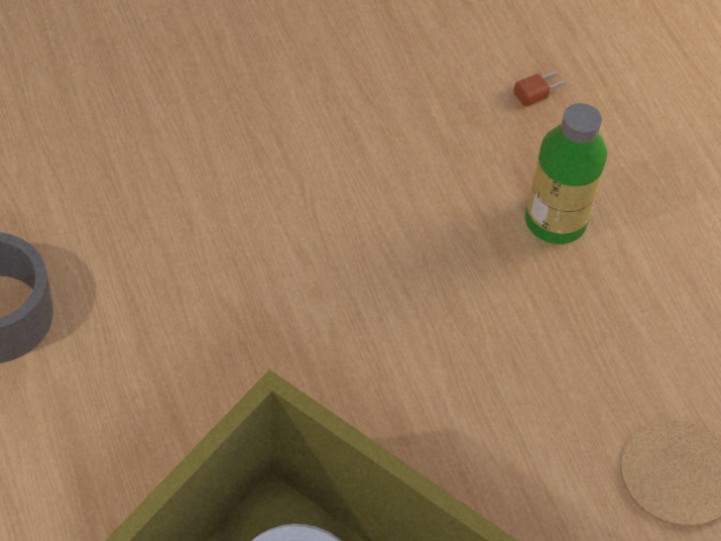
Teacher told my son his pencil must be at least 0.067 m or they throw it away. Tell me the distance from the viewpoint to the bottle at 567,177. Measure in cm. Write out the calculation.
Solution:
True span ≈ 5.1 cm
Opposite edges: (537, 165), (599, 181)
Apparent span = sqrt((599 - 537)^2 + (181 - 165)^2) = 64 px
Focal length ≈ 1600 px
Depth = focal length * true span / apparent span = 1600 * 5.1 / 64 = 127.5 cm
